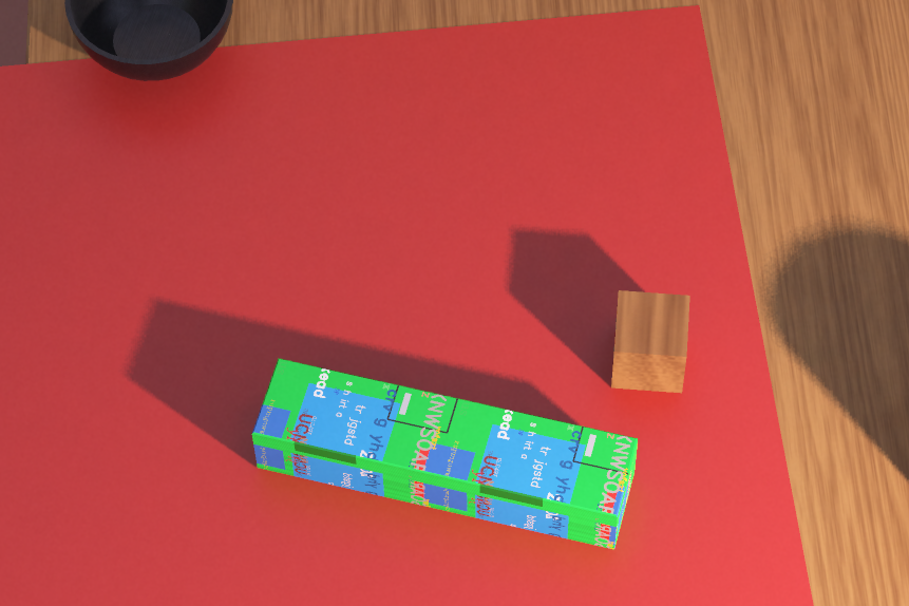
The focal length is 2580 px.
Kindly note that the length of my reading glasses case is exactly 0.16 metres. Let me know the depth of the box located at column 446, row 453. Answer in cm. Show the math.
Physical size ≈ 18.7 cm
Edges: (259, 410), (628, 494)
Size in pixels = sqrt((628 - 259)^2 + (494 - 410)^2) = 378 px
Depth = focal length * physical size / size in pixels = 2580 * 18.7 / 378 = 127.6 cm
